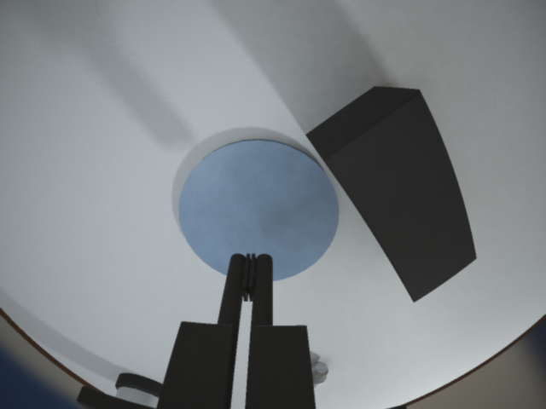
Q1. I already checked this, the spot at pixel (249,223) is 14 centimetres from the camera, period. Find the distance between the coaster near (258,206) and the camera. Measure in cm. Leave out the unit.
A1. 14

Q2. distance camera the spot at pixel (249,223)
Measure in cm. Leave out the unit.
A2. 14

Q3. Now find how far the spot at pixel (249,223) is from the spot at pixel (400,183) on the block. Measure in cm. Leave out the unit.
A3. 8

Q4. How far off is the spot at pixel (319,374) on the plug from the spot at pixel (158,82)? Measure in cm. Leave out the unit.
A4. 25

